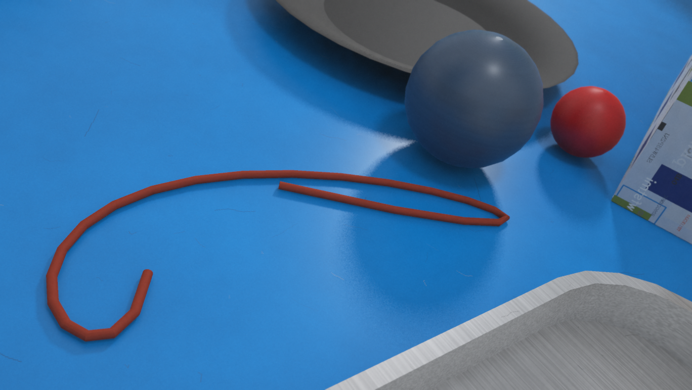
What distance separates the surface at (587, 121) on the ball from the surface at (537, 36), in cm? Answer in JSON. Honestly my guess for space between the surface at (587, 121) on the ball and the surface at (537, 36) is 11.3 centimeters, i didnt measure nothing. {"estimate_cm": 14.3}
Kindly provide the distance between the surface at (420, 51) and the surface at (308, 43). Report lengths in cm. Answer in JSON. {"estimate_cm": 7.5}
